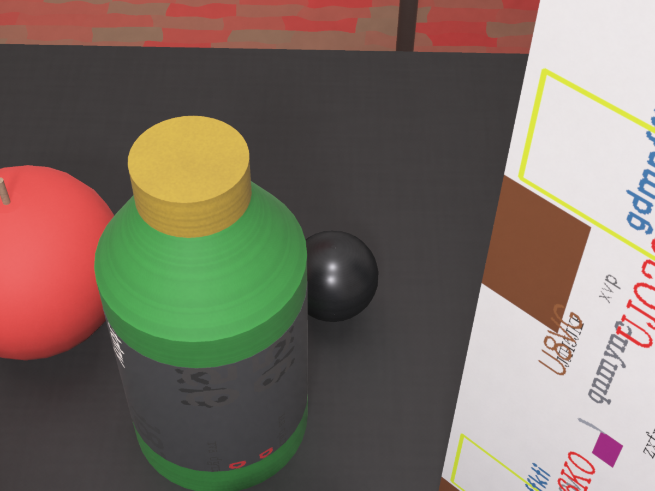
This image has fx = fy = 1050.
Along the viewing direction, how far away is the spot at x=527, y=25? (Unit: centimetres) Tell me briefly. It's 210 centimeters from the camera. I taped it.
Depth: 210 centimeters.
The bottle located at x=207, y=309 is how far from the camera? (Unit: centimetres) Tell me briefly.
The camera is 32.3 centimeters from the bottle located at x=207, y=309.
